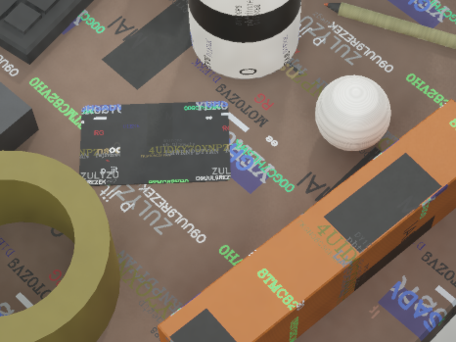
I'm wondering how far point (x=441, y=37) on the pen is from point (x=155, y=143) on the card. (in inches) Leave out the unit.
7.3
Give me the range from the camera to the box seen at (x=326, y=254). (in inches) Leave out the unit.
21.1
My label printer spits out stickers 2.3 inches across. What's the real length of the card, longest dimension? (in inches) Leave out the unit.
3.4
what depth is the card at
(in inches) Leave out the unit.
24.4
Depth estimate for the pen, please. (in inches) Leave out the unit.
25.6
